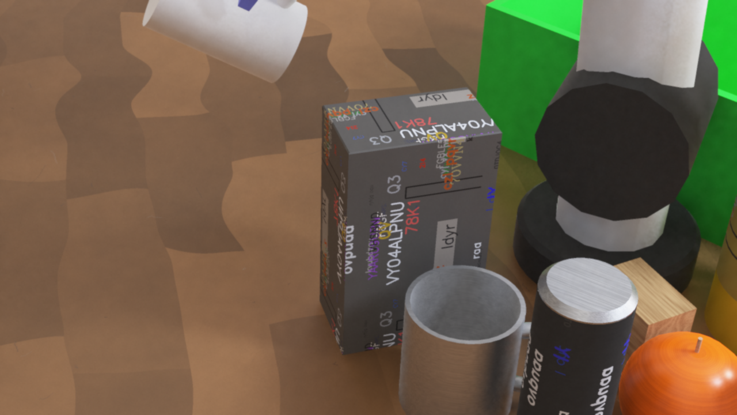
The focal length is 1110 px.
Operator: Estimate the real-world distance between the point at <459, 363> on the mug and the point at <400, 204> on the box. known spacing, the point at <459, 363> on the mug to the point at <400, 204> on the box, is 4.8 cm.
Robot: 4.8 cm
